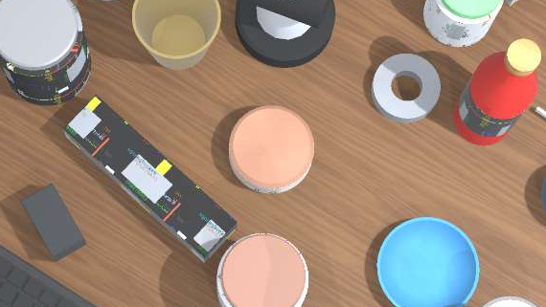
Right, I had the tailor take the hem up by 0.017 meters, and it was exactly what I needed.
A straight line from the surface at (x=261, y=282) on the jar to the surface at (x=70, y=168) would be 0.25 meters long.
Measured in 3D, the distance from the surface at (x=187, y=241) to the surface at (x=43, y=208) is 0.15 meters.
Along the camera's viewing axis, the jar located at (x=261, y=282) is 1.53 meters out.
